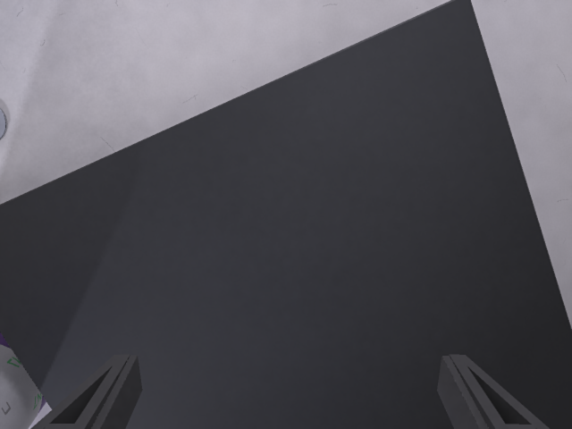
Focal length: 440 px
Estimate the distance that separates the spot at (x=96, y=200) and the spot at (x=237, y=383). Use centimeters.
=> ~11.2 cm.
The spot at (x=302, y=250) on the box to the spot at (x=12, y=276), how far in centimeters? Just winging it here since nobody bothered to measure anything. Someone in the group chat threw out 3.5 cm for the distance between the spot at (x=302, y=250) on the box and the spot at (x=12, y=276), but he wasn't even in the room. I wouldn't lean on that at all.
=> ~13.2 cm.
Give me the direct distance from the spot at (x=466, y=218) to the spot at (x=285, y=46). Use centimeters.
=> ~12.9 cm.
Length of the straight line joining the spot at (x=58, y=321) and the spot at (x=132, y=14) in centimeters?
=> ~15.5 cm.
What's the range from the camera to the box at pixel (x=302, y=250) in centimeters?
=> ~21 cm.
